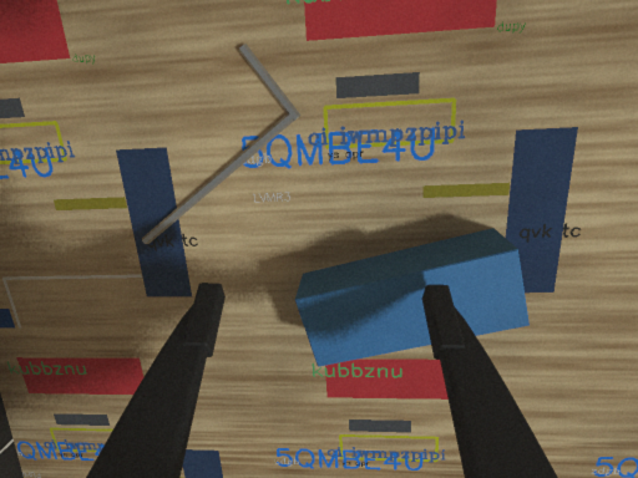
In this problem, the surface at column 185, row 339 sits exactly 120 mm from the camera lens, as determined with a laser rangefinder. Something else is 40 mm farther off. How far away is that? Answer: That comes to 160 mm.
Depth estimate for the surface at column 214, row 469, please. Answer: 219 mm.
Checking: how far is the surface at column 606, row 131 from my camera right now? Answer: That's 148 mm.
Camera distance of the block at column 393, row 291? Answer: The camera is 148 mm from the block at column 393, row 291.
